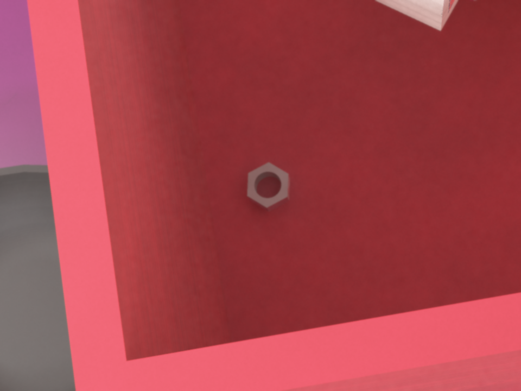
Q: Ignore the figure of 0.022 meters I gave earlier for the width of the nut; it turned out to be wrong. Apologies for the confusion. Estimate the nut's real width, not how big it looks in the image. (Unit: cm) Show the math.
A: Depth ≈ 48.7 cm
Opposite edges: (248, 197), (289, 176)
Apparent size = √((289 − 248)² + (197 − 176)²) = 46 px
Focal length ≈ 1230 px
Physical size = depth × apparent size / focal length = 48.7 × 46 / 1230 = 1.8 cm
